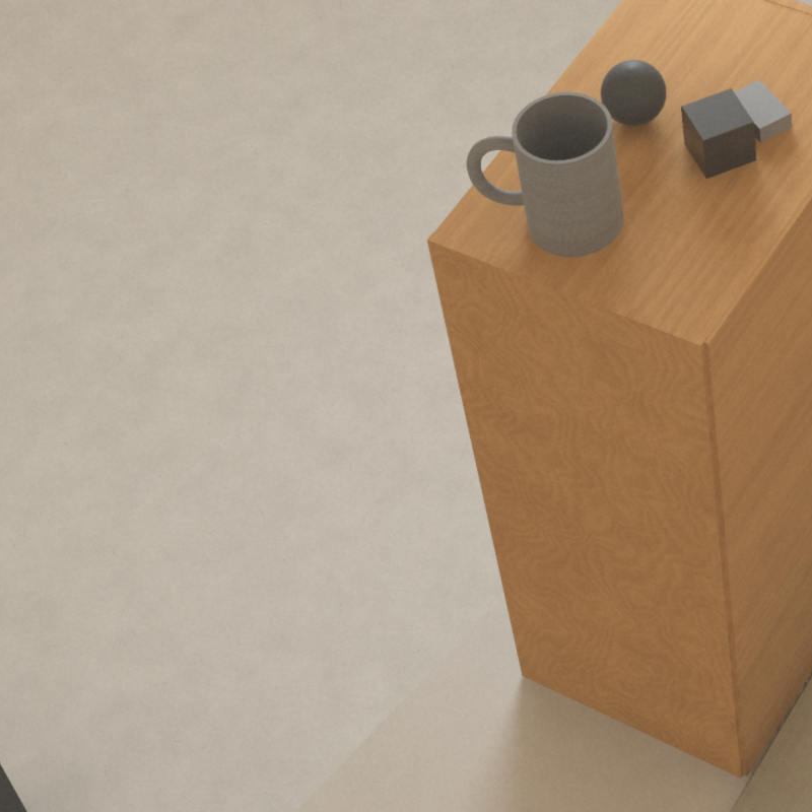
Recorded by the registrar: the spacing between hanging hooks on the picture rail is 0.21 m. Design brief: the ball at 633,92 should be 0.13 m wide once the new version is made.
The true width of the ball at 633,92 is 0.05 m.
